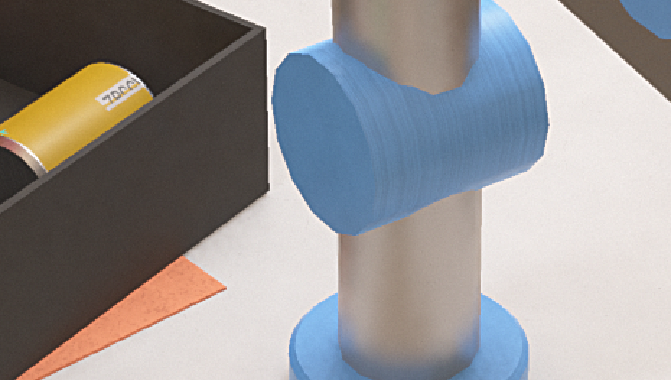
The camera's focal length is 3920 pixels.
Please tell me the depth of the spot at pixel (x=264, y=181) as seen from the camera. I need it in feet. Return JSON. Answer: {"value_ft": 8}
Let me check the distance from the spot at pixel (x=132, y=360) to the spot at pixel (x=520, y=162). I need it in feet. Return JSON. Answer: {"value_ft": 0.9}
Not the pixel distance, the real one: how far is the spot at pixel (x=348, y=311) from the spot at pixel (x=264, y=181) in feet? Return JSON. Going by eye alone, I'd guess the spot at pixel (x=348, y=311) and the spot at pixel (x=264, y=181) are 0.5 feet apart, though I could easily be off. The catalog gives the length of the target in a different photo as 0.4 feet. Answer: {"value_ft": 0.8}
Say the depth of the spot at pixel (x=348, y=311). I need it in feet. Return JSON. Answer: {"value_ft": 7.3}
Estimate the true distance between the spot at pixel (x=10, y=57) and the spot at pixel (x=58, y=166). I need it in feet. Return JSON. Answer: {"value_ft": 1}
